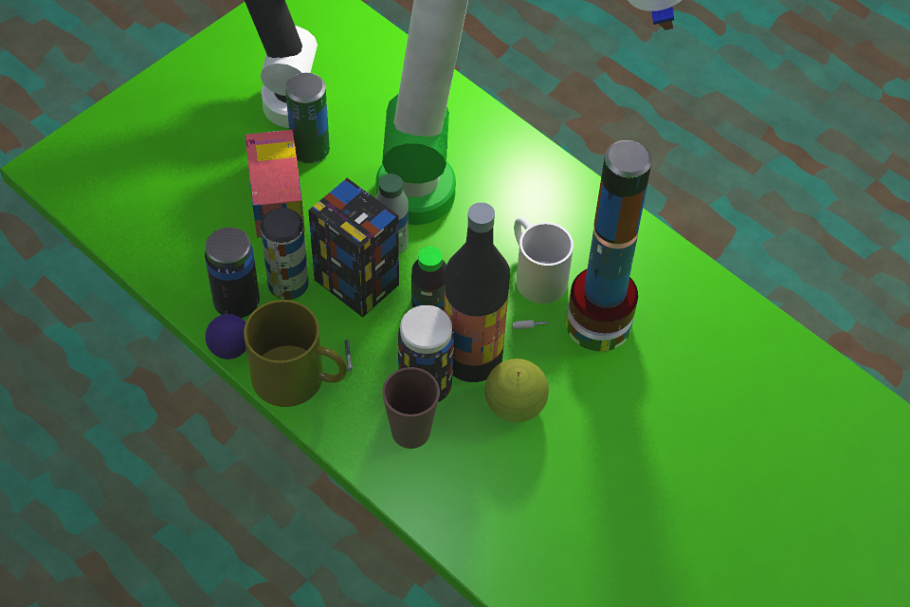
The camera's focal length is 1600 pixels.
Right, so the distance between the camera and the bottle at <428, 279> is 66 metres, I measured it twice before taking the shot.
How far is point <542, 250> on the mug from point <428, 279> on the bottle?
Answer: 0.18 metres
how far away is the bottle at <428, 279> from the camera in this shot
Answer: About 2 metres, going by the photo. Is 66 metres a typo?
